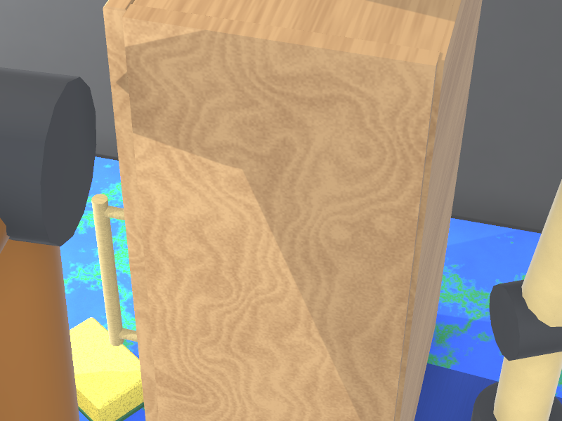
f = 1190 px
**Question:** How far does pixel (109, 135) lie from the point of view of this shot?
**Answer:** Pixel (109, 135) sits about 1346 mm away.

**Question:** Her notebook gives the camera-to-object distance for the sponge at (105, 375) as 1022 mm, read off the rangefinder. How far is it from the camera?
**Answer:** The camera is 1022 mm from the sponge at (105, 375).

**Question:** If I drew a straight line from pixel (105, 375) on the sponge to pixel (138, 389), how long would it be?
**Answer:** 32 mm

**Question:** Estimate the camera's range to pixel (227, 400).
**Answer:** 825 mm from the camera.

